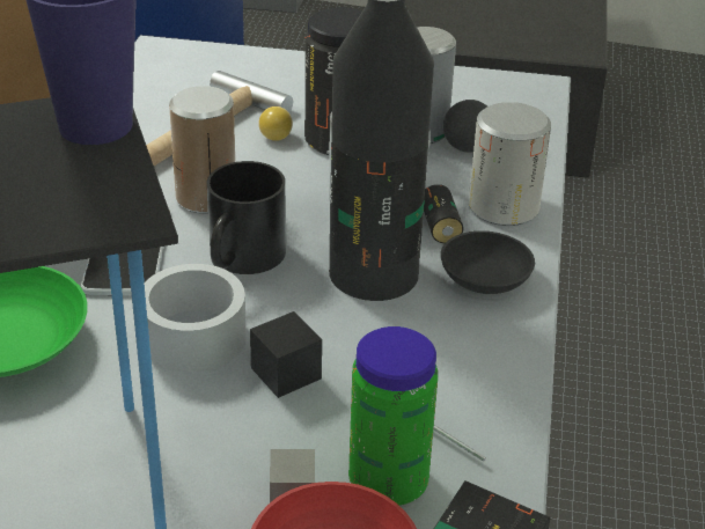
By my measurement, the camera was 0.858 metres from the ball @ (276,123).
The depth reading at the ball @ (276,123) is 0.858 metres.
